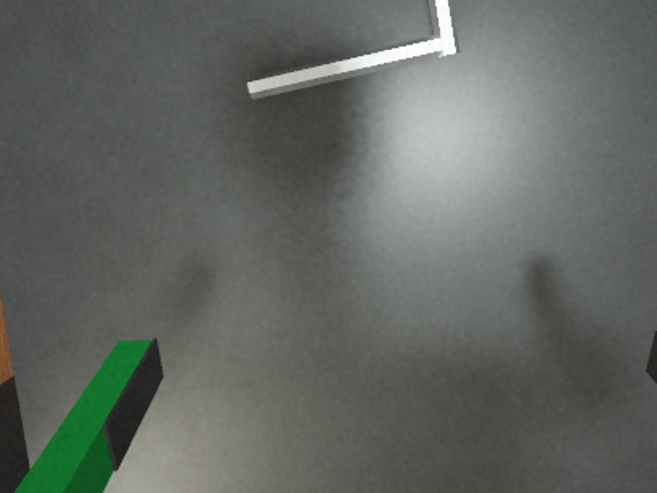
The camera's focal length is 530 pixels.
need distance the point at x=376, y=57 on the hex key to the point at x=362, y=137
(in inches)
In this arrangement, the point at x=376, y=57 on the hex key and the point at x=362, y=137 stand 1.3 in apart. 1.3 in
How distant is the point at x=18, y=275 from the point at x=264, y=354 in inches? 4.9 in
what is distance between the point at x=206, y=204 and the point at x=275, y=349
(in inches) 2.9 in
